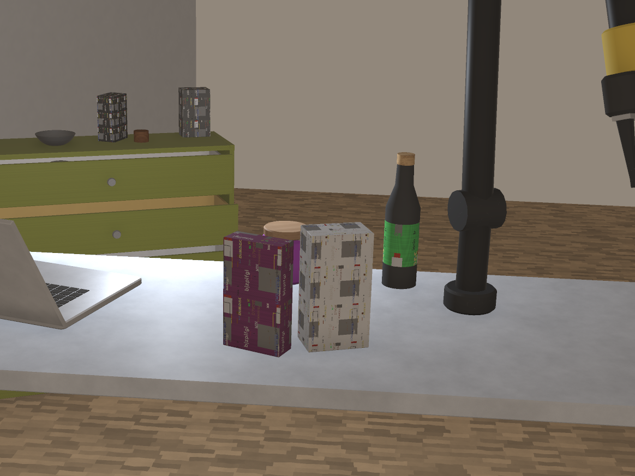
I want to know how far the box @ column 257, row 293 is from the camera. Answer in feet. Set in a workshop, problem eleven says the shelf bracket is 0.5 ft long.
4.6

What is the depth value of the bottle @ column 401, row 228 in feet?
5.5

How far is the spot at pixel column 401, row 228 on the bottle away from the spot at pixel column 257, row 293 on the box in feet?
1.2

